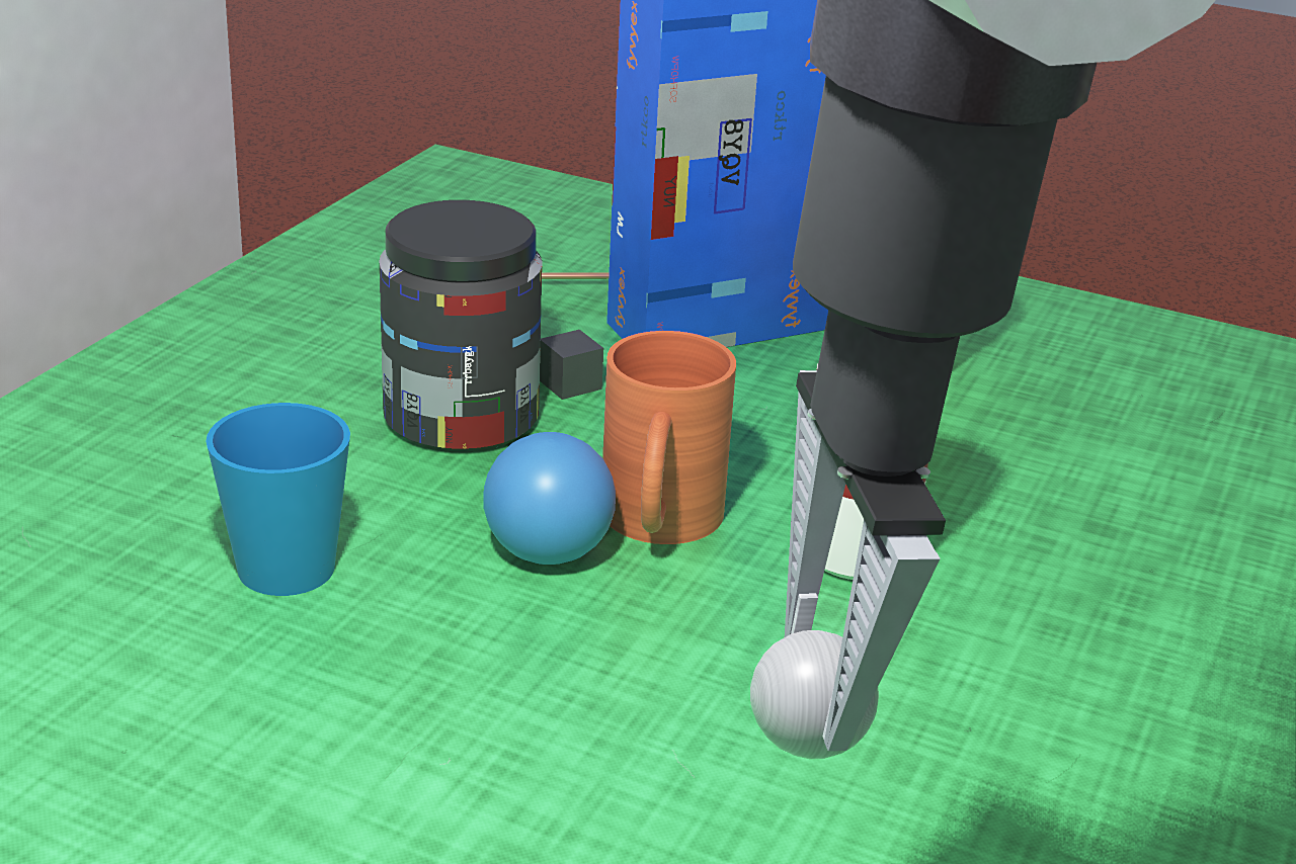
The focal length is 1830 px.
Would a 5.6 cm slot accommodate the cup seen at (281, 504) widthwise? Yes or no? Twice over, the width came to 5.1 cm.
yes

